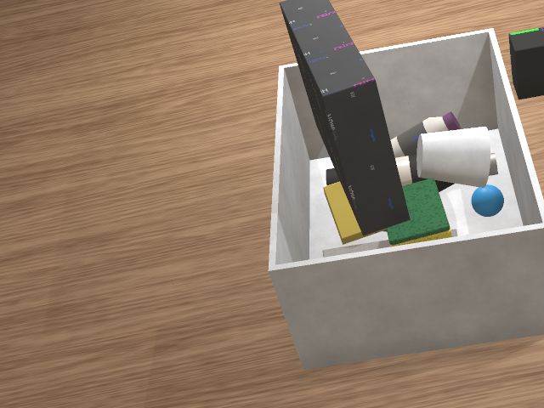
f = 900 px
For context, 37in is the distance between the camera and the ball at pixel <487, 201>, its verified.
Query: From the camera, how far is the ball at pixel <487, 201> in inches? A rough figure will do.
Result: 37in
